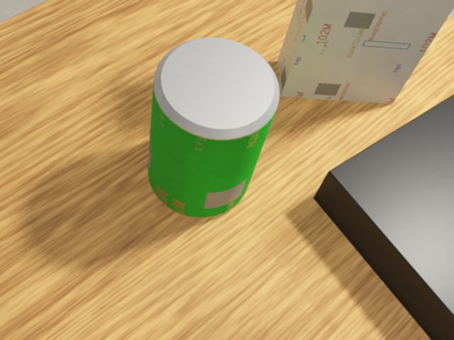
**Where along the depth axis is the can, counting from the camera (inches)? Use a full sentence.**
Seen from the camera, the can lies at a depth of 13.4 in.

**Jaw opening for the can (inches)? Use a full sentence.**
The physical width of the can comes out to 2.8 in.

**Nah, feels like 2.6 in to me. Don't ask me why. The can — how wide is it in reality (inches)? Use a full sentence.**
Edge to edge, the can spans 2.8 in.

